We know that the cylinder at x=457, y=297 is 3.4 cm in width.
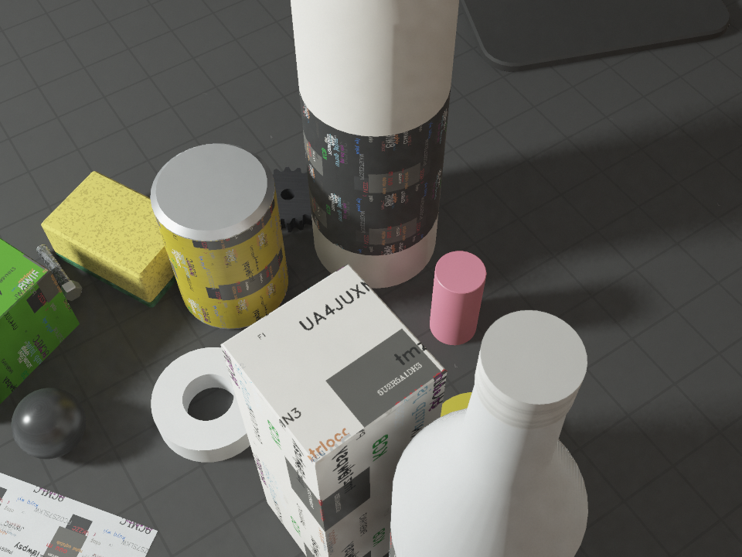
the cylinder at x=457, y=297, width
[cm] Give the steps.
Real size ≈ 3.4 cm (as stated)
Answer: 3.4 cm
